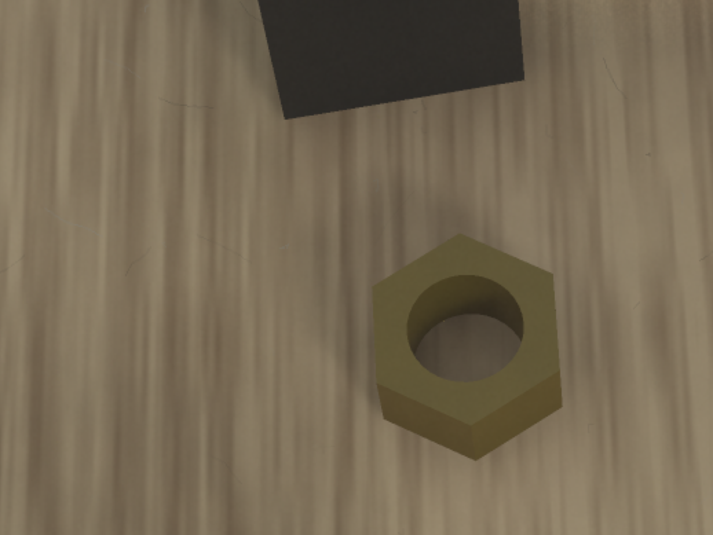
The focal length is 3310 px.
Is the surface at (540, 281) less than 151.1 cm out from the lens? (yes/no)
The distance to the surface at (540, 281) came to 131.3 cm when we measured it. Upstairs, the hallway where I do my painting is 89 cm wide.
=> Yes
